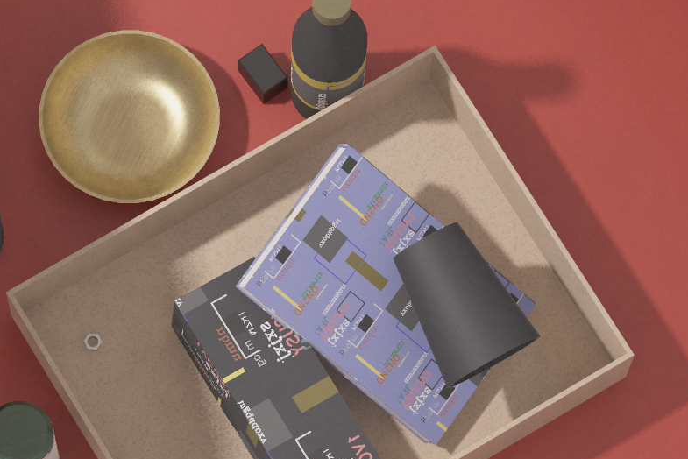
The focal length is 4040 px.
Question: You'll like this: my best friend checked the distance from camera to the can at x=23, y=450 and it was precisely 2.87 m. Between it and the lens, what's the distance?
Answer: 2.87 m

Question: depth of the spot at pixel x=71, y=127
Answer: 3.06 m

